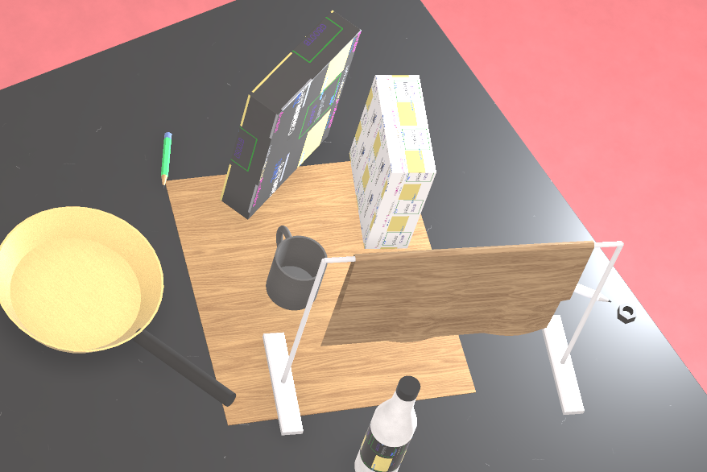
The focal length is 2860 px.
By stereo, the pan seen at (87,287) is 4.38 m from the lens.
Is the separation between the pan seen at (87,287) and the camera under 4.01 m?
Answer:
Nope
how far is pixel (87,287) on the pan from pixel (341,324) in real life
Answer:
About 0.42 m
